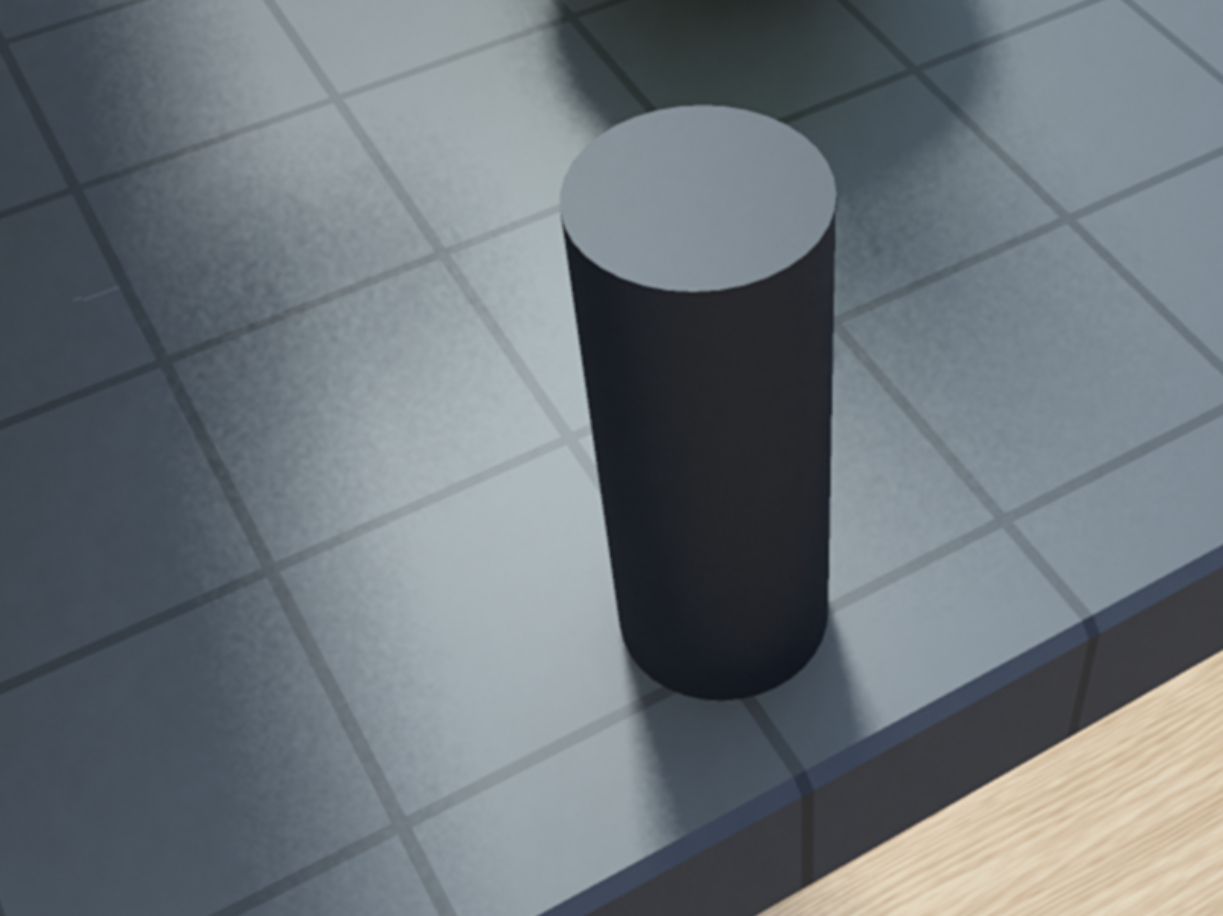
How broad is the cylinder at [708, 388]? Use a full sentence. Edge to edge, the cylinder at [708, 388] spans 2.7 cm.
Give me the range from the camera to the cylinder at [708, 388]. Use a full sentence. Seen from the camera, the cylinder at [708, 388] lies at a depth of 18 cm.
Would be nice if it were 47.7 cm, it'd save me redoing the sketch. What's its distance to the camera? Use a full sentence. The depth of the cylinder at [708, 388] is 18 cm.
